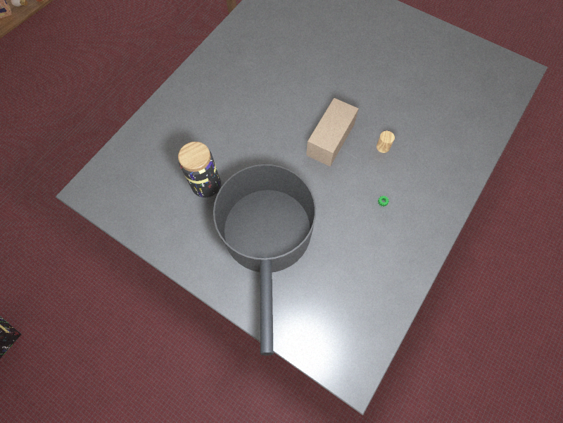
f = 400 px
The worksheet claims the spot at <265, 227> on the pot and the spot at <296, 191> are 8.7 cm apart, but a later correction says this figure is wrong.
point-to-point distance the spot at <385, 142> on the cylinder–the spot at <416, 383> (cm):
97.3
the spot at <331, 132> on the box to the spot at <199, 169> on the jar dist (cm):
31
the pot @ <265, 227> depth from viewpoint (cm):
88.9
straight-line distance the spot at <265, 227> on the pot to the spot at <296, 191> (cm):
10.5
